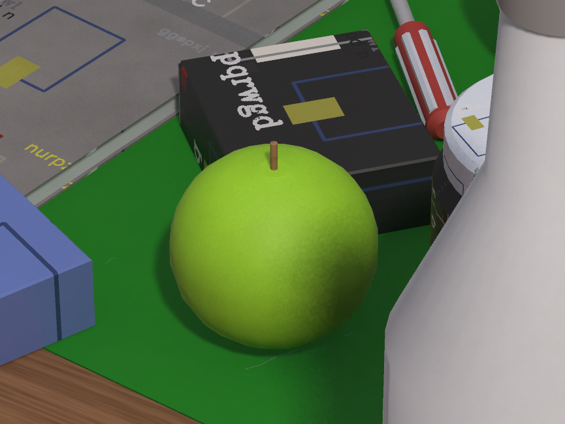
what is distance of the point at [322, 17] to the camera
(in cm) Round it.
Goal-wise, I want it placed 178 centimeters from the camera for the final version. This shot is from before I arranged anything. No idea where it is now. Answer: 117
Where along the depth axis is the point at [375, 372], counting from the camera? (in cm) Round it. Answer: 100
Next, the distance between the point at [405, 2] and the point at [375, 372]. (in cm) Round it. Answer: 21
